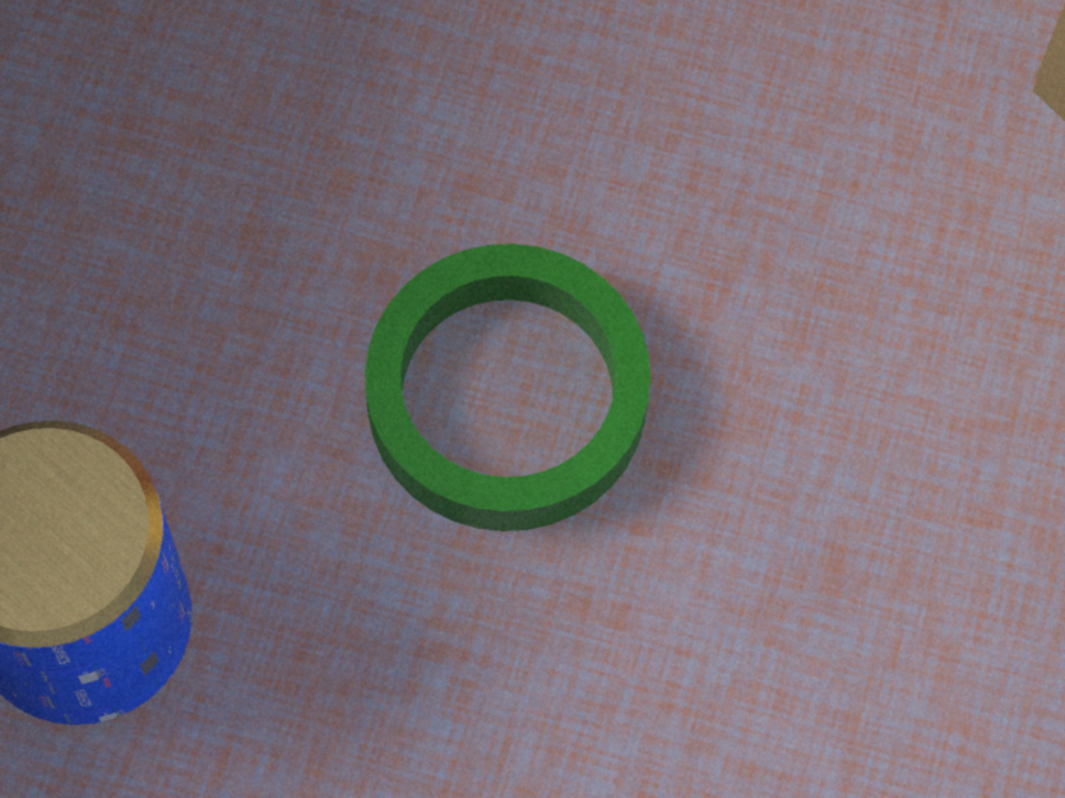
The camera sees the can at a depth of 90.7 cm.
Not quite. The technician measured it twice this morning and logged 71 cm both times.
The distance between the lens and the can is 71 cm.
